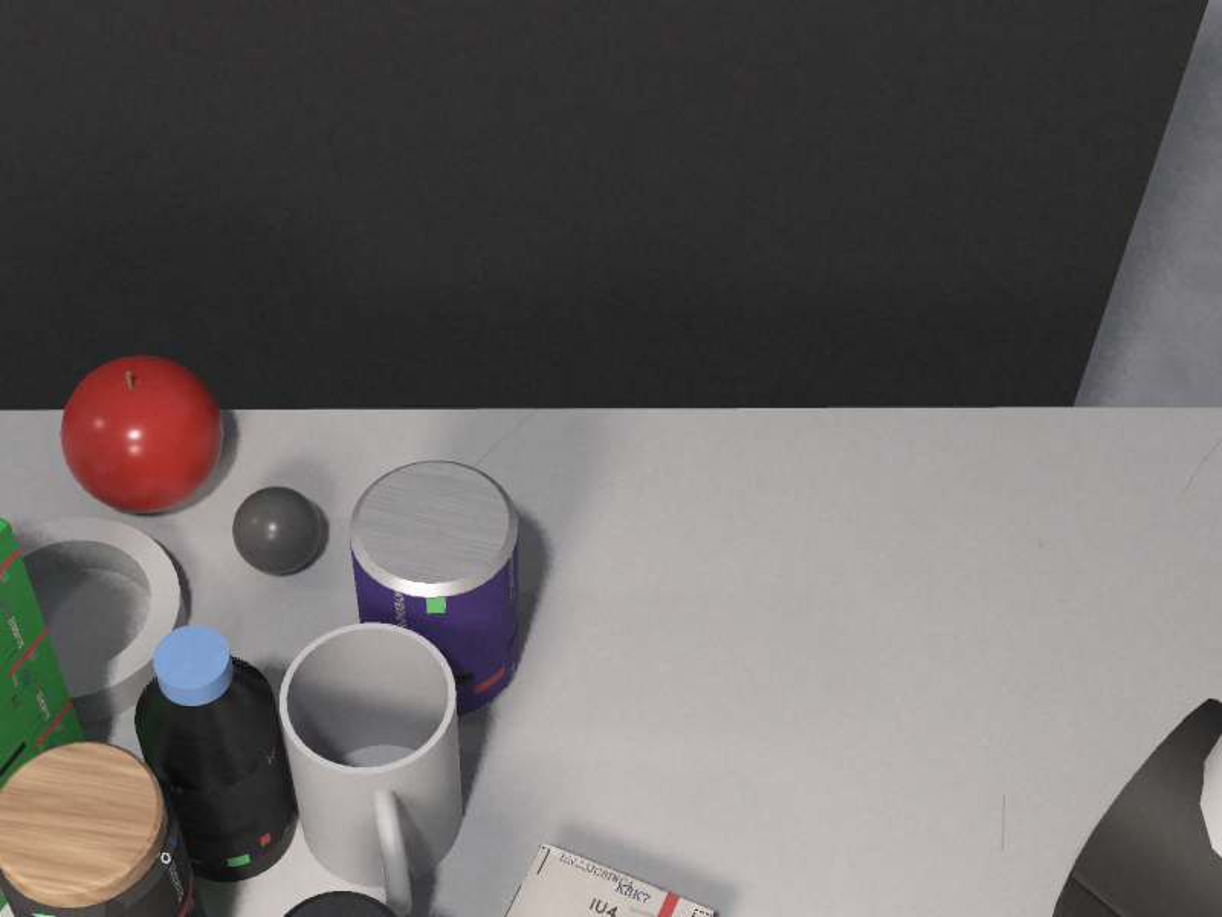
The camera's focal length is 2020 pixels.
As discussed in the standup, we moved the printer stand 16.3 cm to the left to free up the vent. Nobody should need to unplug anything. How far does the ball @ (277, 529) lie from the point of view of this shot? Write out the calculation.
Physical size ~ 4.2 cm
Edges: (245, 560), (307, 499)
Size in the image = sqrt((307 - 245)**2 + (560 - 499)**2) = 87 px
Distance = focal length * physical size / size in the image = 2020 * 4.2 / 87 = 97.5 cm
